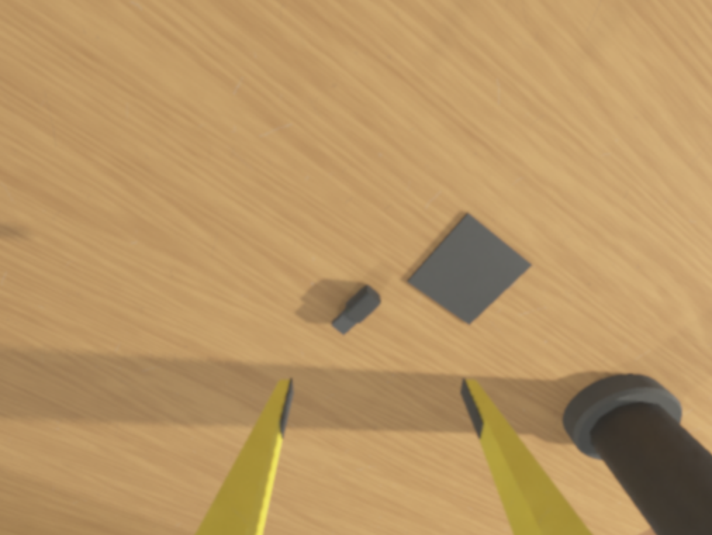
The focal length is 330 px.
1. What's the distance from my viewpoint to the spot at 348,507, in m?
0.359 meters
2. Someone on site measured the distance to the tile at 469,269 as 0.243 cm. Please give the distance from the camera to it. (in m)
0.243 cm can't be right. It looks like about 0.243 meters.
